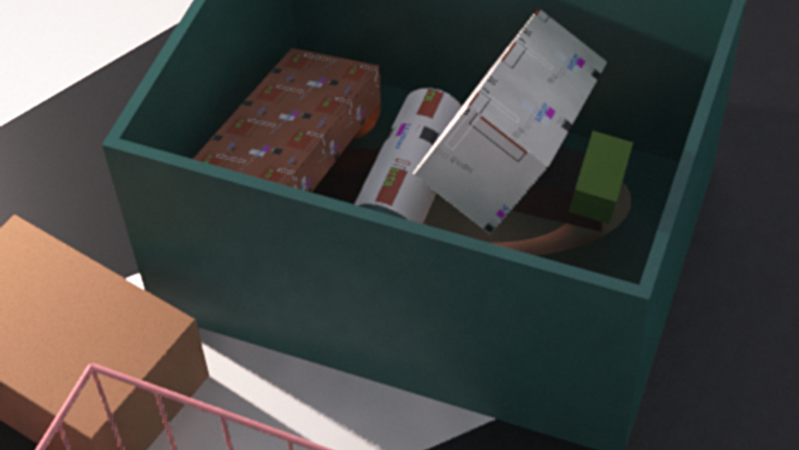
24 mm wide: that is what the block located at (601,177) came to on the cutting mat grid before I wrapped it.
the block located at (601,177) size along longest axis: 49 mm
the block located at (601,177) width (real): 24 mm
